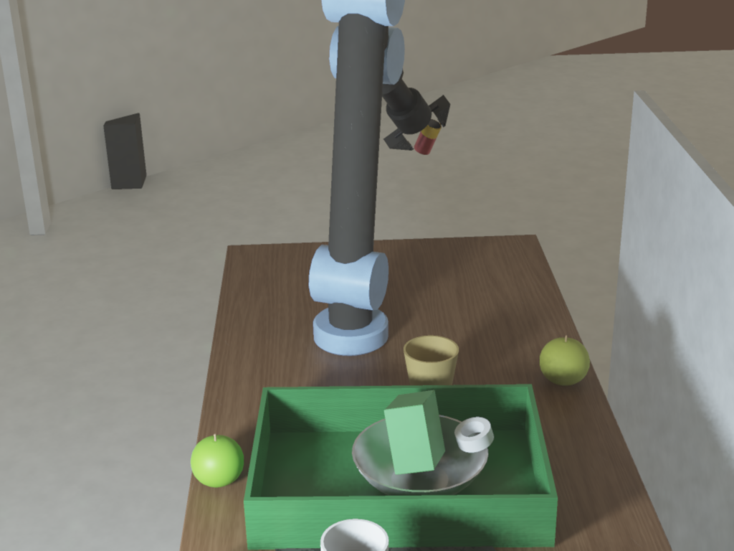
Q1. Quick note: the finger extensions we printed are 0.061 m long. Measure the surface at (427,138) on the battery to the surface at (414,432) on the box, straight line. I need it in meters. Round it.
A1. 0.8 m.

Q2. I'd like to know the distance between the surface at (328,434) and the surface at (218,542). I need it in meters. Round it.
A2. 0.3 m.

